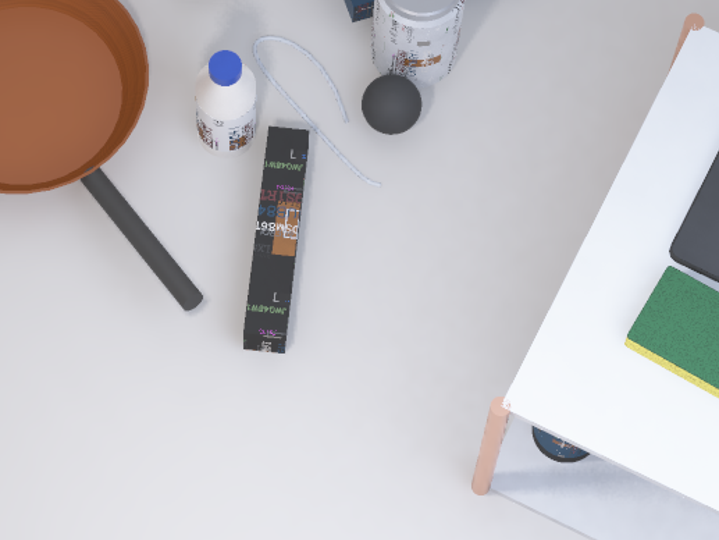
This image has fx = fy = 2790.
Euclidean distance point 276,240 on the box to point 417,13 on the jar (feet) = 0.8
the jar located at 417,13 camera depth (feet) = 8.2
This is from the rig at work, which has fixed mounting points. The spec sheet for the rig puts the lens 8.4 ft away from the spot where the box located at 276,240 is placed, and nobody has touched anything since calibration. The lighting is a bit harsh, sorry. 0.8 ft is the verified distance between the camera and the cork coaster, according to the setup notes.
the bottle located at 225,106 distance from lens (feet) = 8.3
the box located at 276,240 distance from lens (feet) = 8.4
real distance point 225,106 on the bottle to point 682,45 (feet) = 1.4
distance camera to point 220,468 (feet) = 8.3
